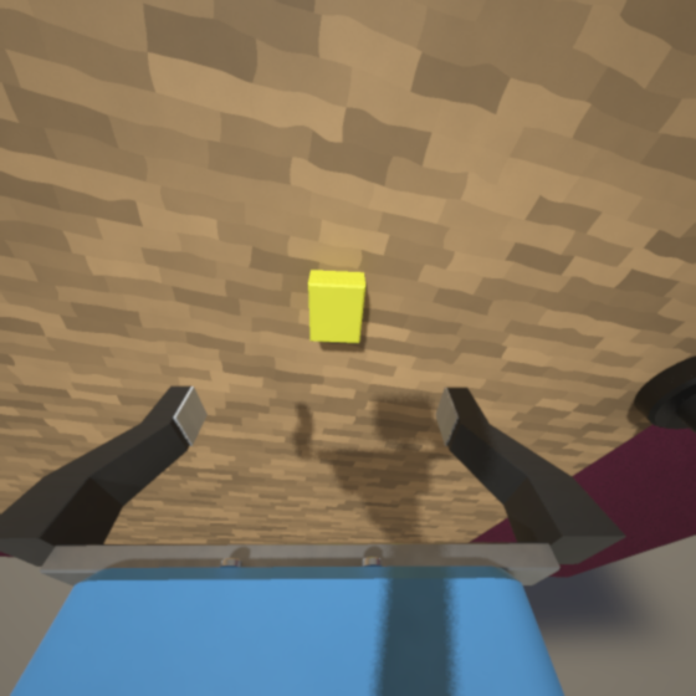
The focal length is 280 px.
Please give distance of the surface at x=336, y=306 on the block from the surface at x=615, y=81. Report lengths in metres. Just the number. 0.167
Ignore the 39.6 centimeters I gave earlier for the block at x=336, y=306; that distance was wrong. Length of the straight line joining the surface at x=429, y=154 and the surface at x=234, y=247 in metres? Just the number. 0.121
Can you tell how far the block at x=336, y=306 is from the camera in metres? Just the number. 0.175
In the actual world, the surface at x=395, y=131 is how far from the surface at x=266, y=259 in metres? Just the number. 0.098
